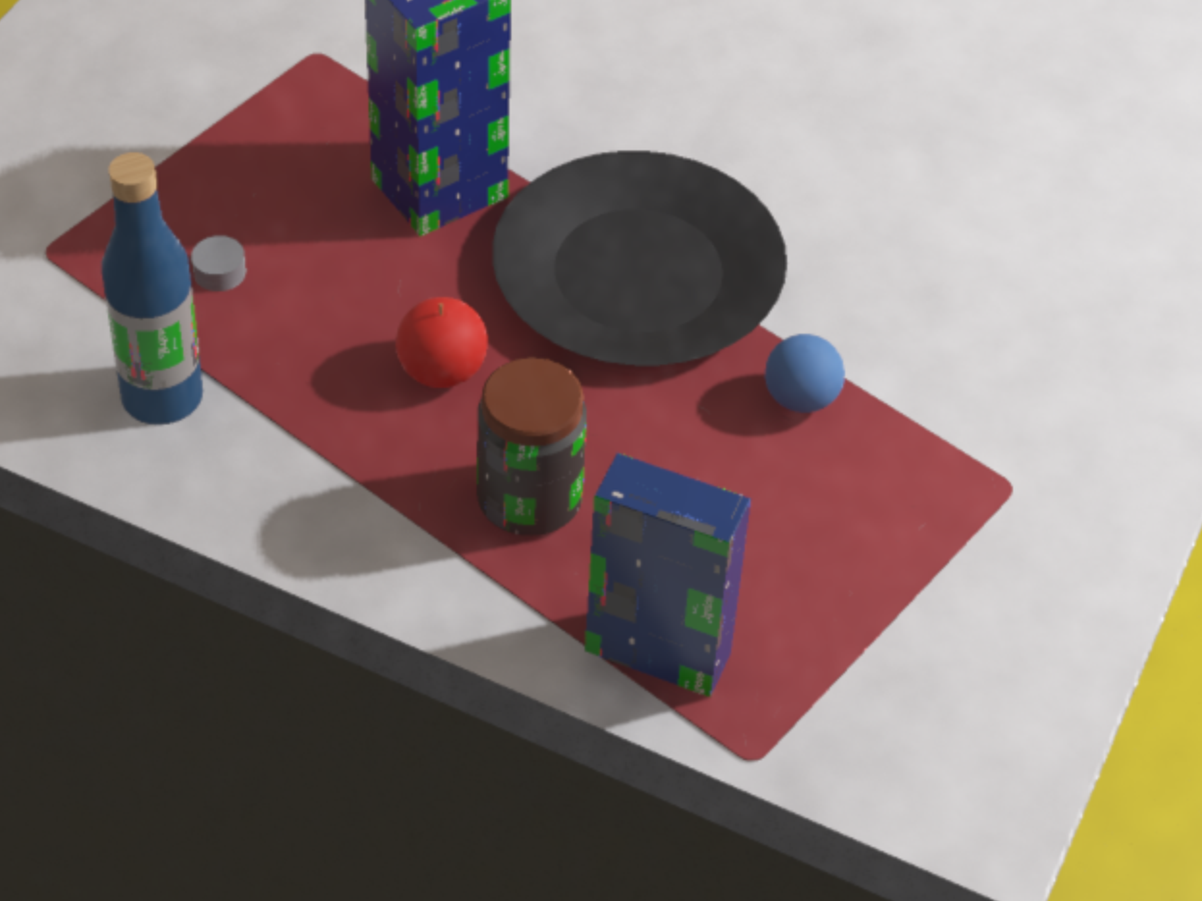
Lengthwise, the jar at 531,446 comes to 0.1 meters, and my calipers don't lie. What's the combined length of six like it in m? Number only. 0.6
